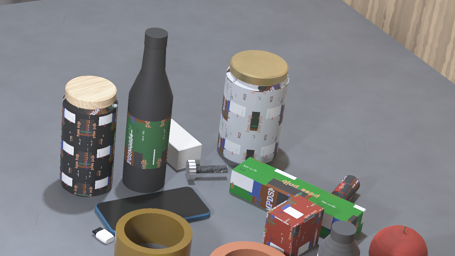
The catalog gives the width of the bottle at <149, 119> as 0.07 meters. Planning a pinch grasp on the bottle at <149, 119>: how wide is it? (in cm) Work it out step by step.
True size = 7.0 cm (given)
There's nothing to calculate: the width is 7.0 cm.
